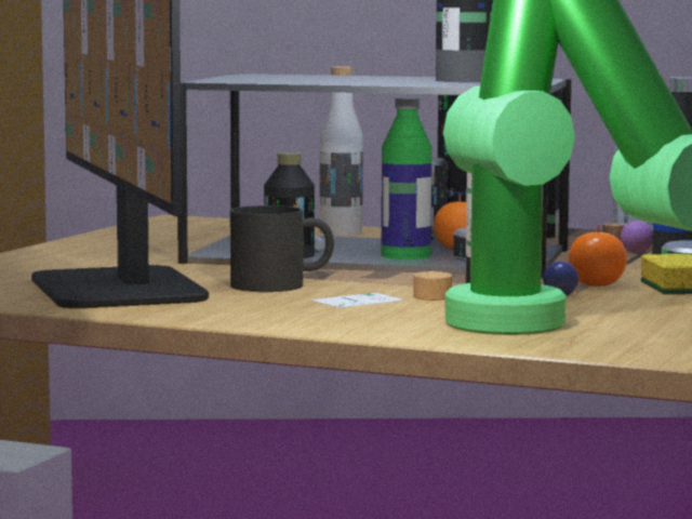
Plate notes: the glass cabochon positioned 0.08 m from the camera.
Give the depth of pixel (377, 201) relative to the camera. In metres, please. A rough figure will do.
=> 5.1 m.
